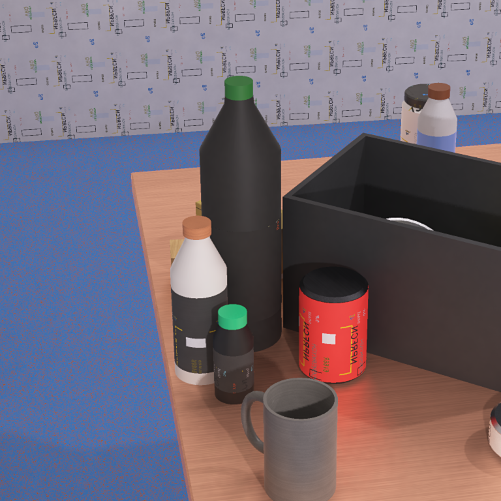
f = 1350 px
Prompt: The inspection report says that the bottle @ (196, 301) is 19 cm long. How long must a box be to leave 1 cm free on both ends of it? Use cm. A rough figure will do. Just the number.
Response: 21

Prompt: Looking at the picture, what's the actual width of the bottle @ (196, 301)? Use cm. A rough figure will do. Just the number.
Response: 6

